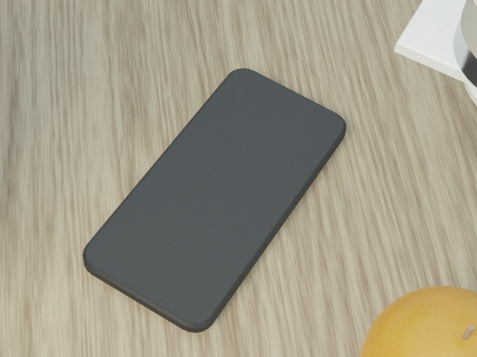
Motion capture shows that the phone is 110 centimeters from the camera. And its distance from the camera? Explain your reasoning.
Depth ≈ 110.0 cm (your figure)
There's nothing to calculate: the depth is 110.0 cm.
